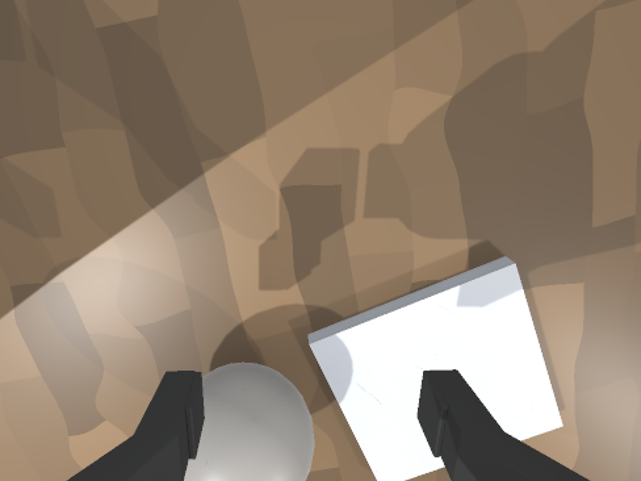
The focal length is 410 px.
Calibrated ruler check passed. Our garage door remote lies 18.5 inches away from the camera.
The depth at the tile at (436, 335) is 7 inches.
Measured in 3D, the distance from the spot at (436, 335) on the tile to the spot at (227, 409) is 3.6 inches.
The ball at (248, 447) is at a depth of 5.3 inches.
